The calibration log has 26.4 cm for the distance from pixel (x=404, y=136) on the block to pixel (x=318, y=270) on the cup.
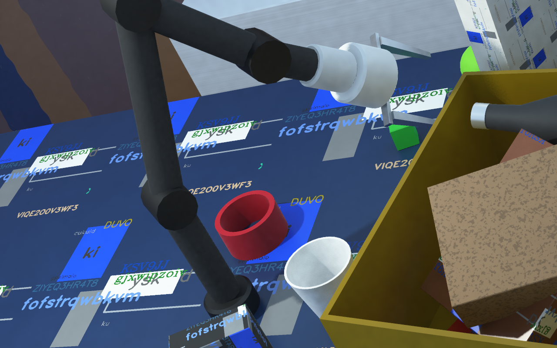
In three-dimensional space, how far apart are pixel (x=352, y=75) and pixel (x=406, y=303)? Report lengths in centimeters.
27.5 cm
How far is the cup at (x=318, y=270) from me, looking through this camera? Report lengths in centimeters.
122 cm
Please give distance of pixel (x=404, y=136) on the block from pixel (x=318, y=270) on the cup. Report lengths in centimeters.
26.4 cm
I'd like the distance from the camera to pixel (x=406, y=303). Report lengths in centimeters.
108.7 cm
